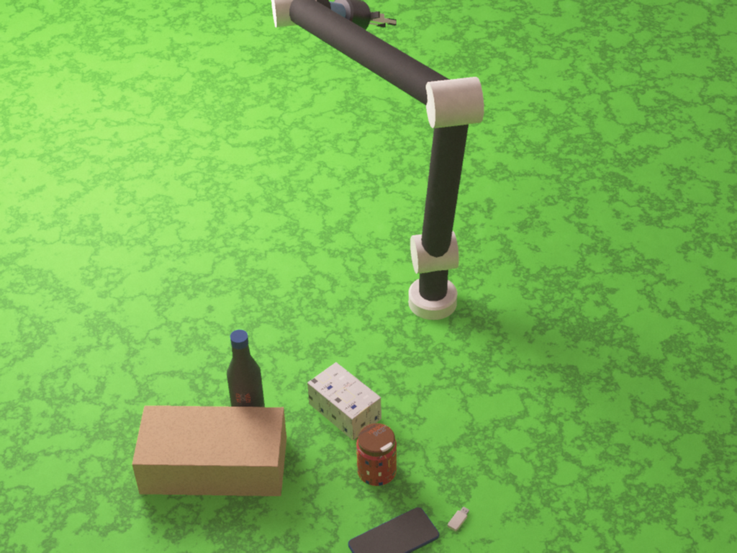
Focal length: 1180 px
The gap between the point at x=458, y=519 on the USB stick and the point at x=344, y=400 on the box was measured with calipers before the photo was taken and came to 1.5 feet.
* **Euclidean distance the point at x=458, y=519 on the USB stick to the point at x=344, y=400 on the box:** 1.5 feet
